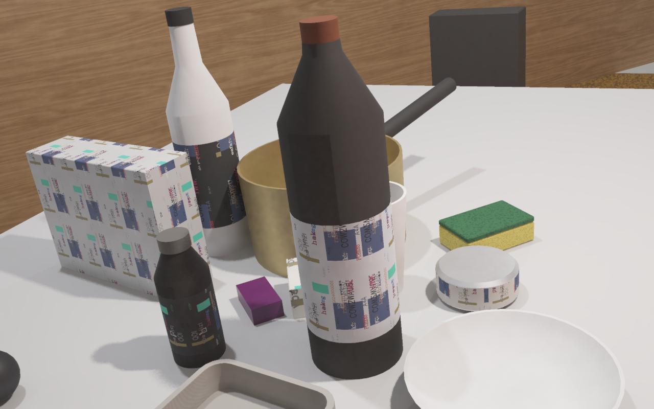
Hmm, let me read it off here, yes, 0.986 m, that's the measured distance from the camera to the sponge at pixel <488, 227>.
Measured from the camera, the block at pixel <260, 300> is 0.901 m away.
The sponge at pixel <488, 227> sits 0.986 m from the camera.
